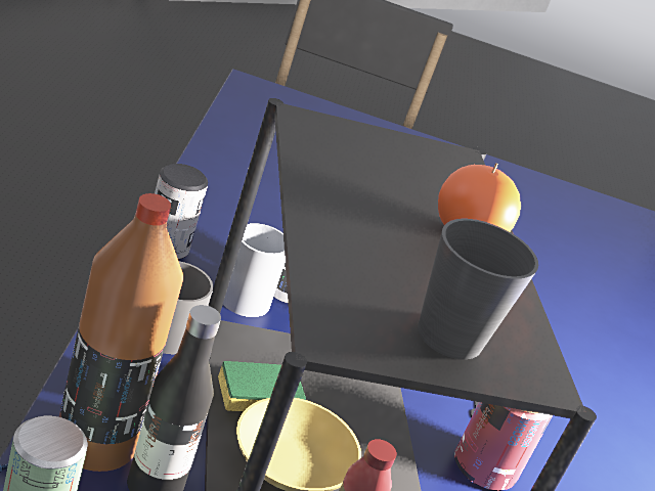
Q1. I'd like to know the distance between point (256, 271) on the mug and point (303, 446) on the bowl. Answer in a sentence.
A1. Between point (256, 271) on the mug and point (303, 446) on the bowl, the distance is 10.2 in.

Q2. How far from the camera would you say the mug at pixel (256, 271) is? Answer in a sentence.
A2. The depth of the mug at pixel (256, 271) is 53.8 in.

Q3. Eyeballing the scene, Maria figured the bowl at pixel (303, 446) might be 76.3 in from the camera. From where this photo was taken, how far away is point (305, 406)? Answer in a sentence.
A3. The distance between the lens and point (305, 406) is 48.4 in.

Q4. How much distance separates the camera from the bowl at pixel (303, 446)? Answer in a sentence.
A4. The z-distance from the camera to the bowl at pixel (303, 446) is 47.6 in.

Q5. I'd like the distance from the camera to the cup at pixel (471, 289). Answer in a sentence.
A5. The cup at pixel (471, 289) sits 33 in from the camera.

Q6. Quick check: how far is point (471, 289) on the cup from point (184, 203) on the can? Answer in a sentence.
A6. In the real scene, point (471, 289) on the cup and point (184, 203) on the can are separated by 25.6 in, point to point.

